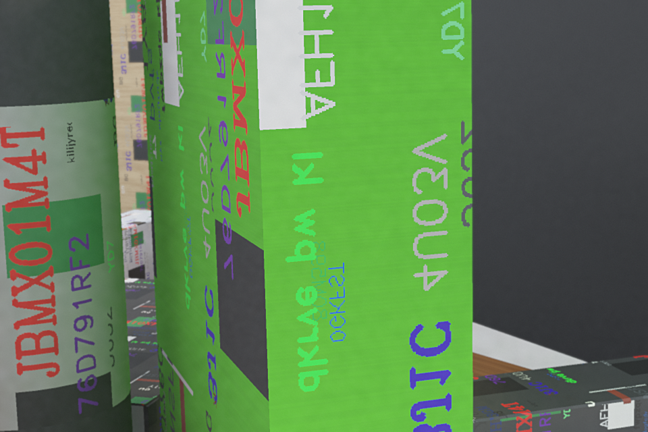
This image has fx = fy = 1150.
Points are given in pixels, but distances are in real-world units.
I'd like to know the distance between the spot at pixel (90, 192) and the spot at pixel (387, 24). About 15 cm
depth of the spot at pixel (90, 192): About 40 cm
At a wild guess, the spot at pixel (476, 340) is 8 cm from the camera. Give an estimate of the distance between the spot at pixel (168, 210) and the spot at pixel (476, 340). About 28 cm
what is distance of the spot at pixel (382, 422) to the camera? About 31 cm
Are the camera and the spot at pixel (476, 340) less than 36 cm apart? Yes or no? No
